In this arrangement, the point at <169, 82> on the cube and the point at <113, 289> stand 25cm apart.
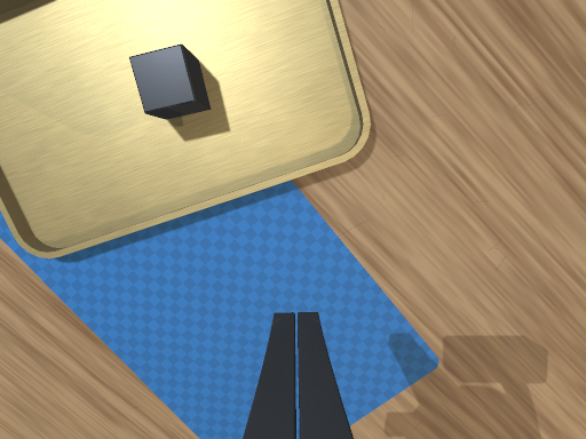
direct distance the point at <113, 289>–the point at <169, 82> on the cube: 25cm
